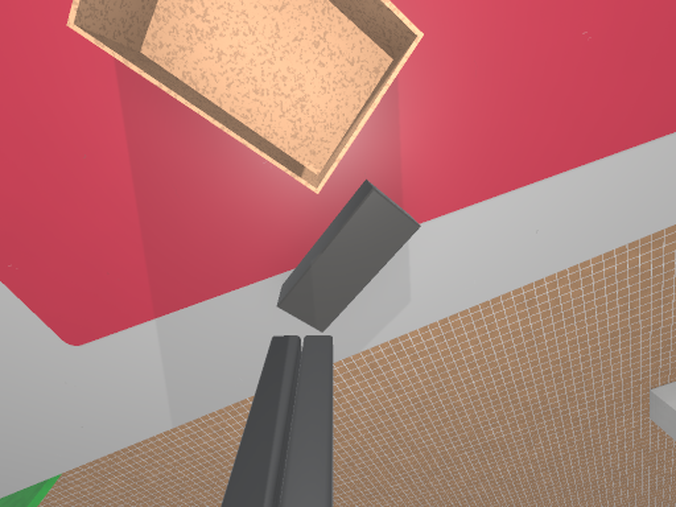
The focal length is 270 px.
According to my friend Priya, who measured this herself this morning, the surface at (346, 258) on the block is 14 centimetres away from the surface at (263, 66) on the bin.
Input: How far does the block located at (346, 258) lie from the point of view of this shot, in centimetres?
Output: It's 20.5 cm away.
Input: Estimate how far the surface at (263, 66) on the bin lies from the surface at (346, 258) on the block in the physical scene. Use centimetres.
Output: Using the given value, 14 cm.
